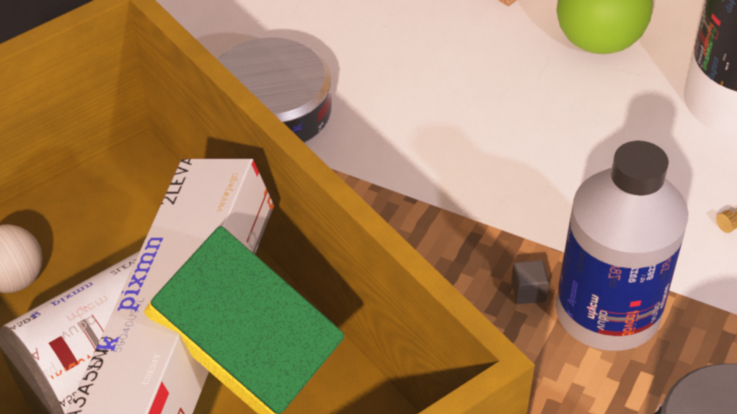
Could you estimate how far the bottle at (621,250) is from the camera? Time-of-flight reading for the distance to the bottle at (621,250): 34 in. 34 in
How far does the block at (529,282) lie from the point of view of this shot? around 37.4 in
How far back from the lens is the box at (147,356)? around 30.9 in
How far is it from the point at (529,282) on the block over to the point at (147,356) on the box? around 11.3 in
